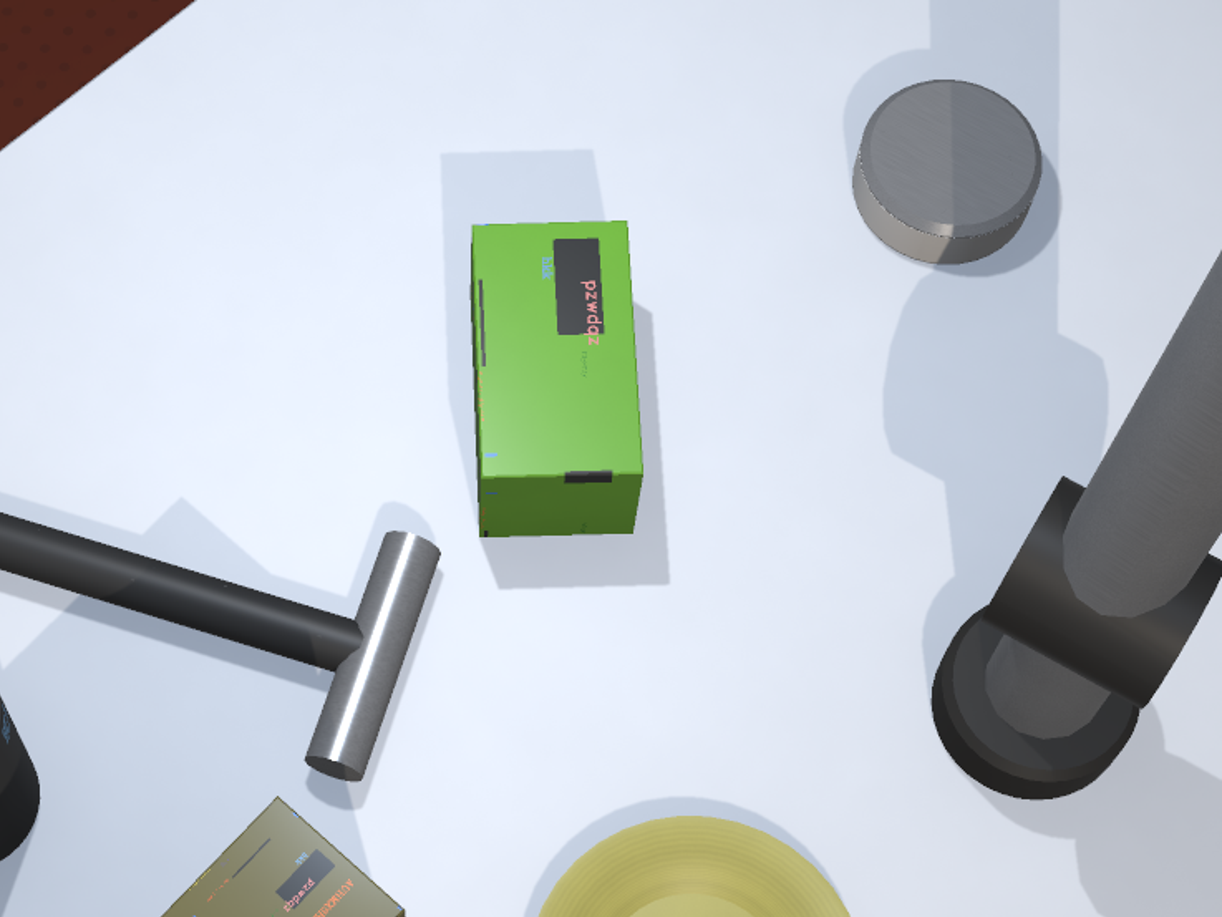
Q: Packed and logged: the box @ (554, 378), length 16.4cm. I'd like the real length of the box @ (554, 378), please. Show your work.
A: Real size = 16.4 cm (from the question)
So the length is 16.4 cm.
